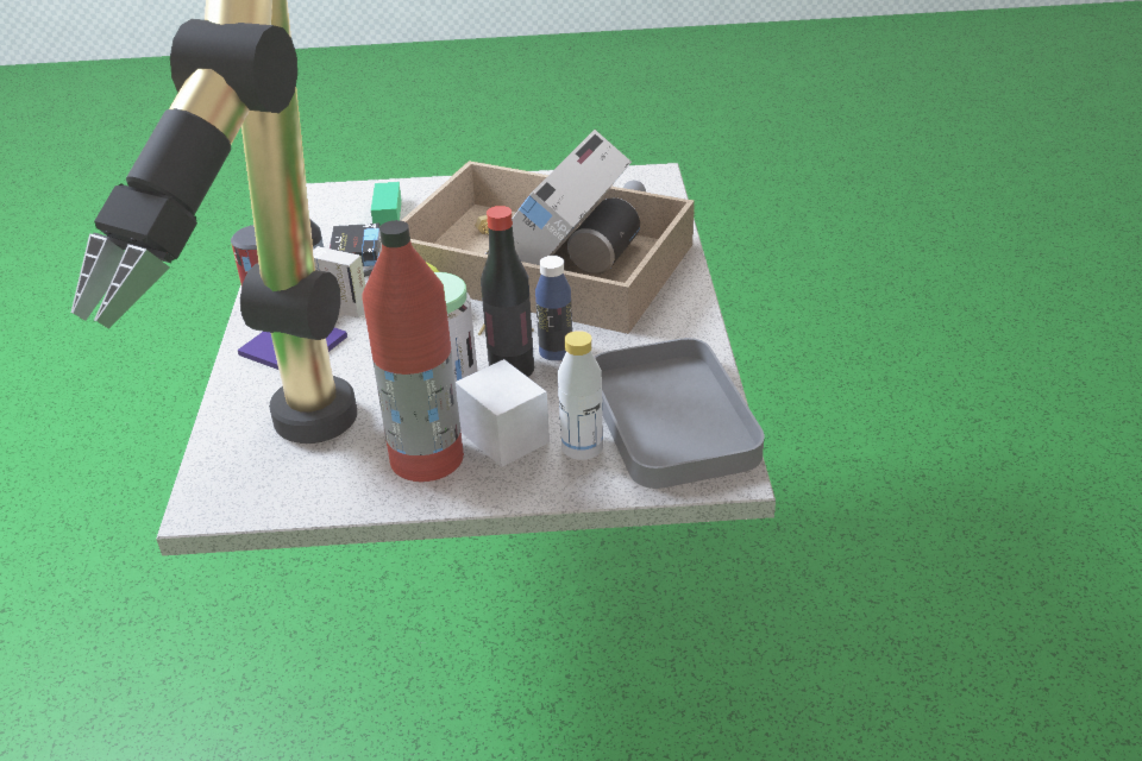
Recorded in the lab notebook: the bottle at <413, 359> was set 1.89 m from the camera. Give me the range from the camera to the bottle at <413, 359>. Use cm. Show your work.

Depth ≈ 189.0 cm (given)
So the depth is 189.0 cm.
